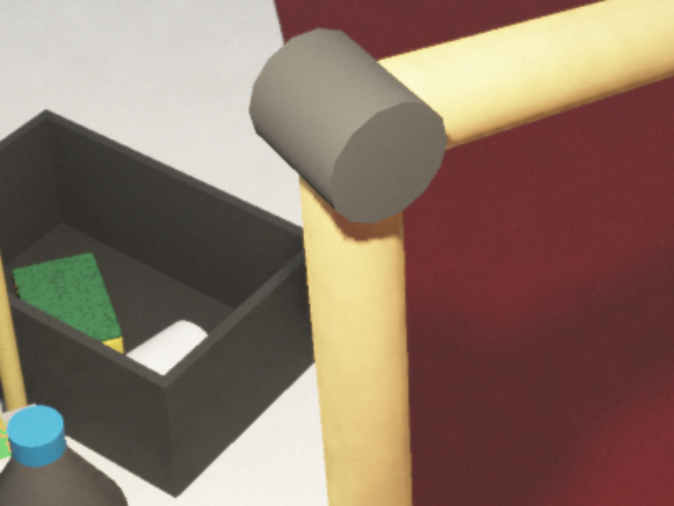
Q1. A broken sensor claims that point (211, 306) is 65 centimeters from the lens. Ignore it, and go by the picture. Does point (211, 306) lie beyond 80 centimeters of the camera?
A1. Yes.

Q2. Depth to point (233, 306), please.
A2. 140 centimeters.

